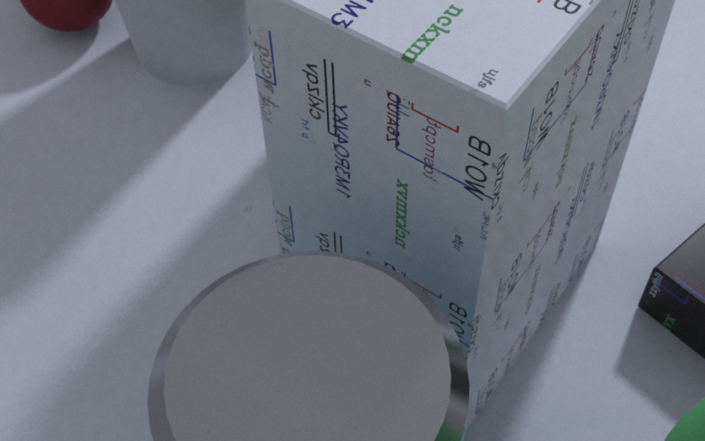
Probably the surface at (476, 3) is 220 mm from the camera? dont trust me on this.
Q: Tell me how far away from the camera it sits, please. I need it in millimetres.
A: 202 mm
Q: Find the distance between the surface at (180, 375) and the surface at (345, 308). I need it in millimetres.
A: 37 mm
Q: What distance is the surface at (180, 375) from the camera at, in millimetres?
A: 193 mm
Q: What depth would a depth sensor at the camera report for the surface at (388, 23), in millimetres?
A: 199 mm
